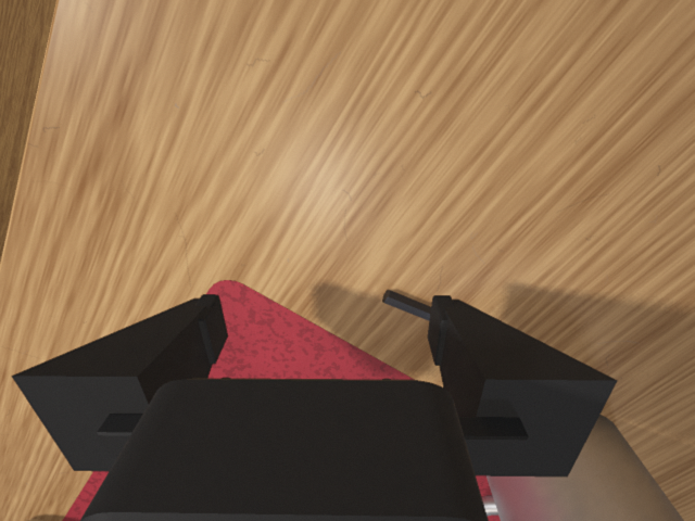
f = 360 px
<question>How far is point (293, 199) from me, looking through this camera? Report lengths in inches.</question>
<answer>5.7</answer>
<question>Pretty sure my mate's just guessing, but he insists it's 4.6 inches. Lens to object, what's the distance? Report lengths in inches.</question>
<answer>5.7</answer>
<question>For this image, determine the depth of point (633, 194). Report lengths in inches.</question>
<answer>5.6</answer>
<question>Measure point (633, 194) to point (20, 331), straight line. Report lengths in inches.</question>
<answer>11.5</answer>
